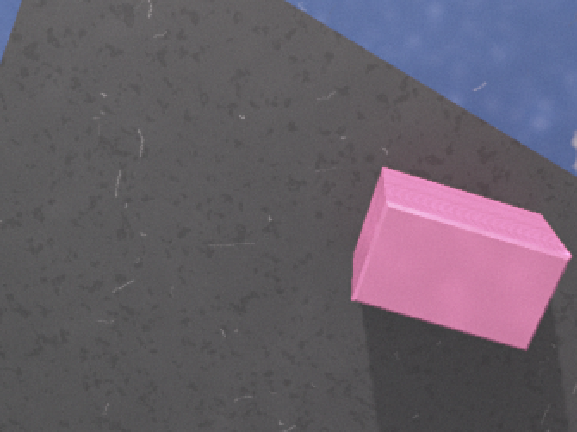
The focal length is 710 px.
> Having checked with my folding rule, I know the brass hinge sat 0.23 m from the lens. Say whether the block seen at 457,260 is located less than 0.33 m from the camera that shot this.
Yes
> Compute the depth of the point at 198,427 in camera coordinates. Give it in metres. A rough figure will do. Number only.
0.29
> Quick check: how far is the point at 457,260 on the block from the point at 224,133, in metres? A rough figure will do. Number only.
0.09
